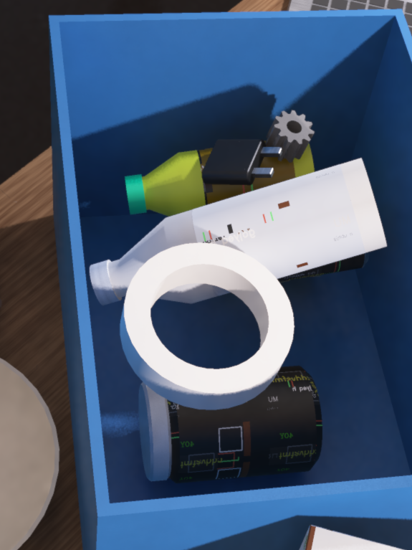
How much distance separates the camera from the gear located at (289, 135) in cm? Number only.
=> 81.7
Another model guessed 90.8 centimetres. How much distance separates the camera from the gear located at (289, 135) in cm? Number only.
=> 81.7
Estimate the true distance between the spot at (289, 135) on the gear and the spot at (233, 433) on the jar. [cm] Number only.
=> 22.5
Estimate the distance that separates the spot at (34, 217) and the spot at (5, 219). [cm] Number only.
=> 2.4
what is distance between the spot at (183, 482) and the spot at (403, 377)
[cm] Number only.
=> 19
